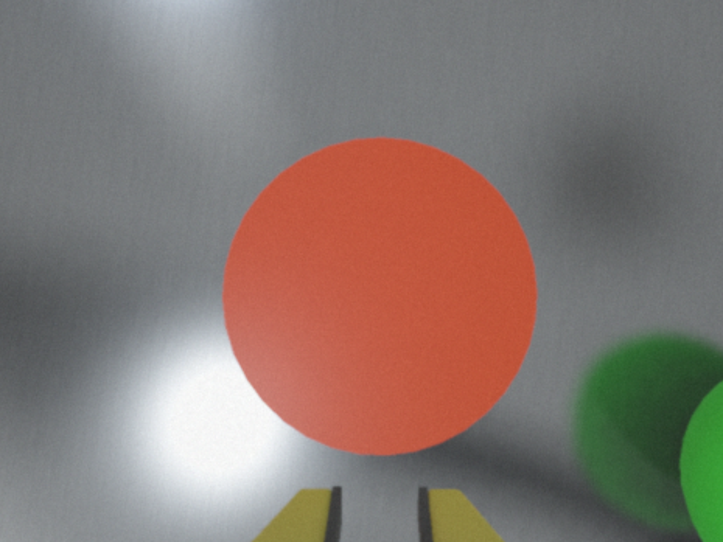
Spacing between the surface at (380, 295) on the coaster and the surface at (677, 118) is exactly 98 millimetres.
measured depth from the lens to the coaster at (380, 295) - 157 millimetres.
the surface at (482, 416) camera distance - 162 millimetres.
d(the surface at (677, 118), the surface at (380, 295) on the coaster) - 98 millimetres.
